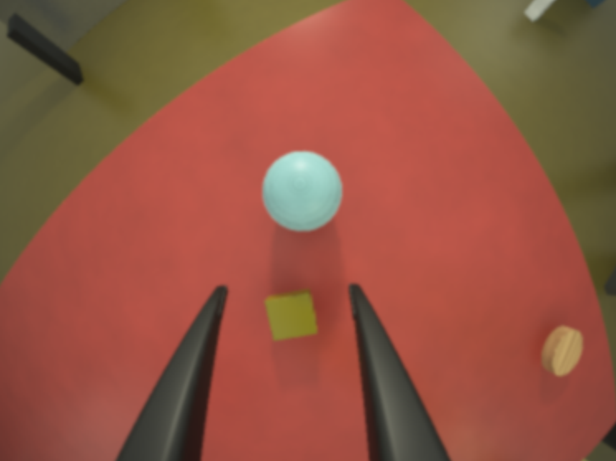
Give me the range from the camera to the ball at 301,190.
212 millimetres

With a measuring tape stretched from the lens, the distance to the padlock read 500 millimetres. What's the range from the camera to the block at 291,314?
245 millimetres

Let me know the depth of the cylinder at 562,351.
237 millimetres

